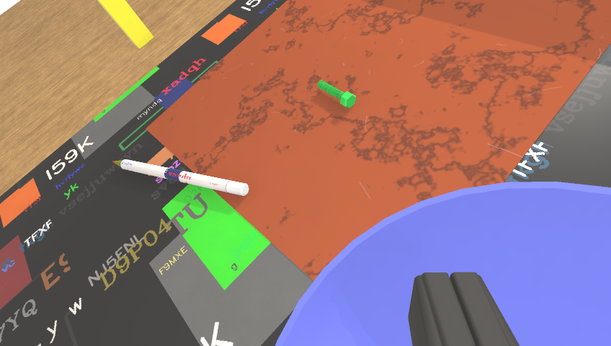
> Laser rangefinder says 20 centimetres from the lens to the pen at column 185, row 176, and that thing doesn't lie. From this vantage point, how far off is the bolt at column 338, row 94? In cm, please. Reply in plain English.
The depth is 19.6 centimetres.
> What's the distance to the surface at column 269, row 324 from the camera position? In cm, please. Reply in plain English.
14.6 centimetres.
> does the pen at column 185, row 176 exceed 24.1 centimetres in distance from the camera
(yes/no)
no
